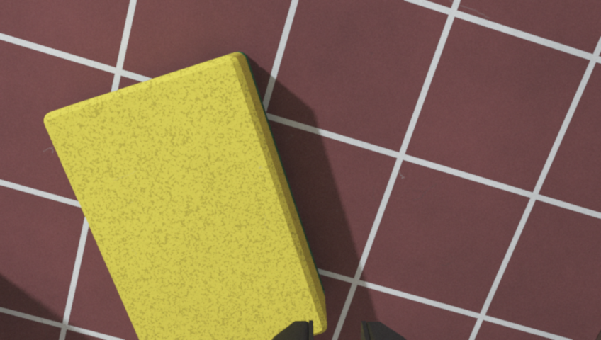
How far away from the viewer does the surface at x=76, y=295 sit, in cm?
23.4
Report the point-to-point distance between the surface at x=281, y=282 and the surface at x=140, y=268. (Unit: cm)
5.2
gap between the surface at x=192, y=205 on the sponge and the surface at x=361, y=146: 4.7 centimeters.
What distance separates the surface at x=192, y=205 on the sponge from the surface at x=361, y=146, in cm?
4.7
